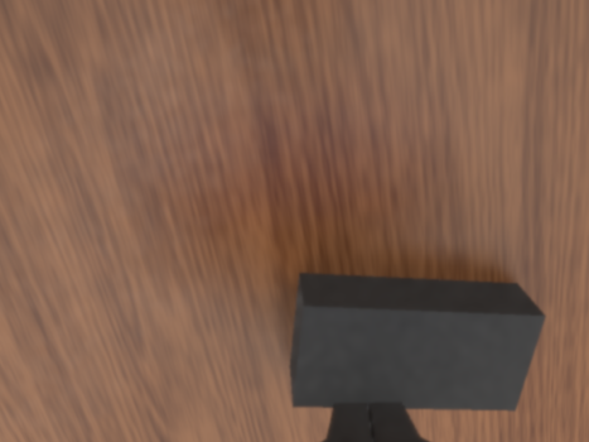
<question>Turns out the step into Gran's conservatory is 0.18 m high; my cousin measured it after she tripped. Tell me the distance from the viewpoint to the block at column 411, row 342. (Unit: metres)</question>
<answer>0.135 m or so.</answer>
